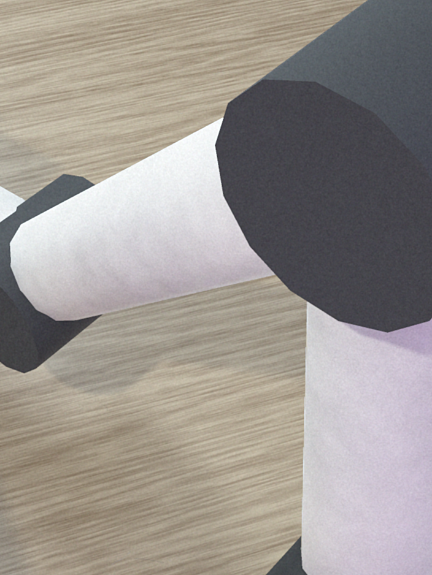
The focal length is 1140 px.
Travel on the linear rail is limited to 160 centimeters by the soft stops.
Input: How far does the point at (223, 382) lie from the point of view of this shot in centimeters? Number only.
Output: 68.2
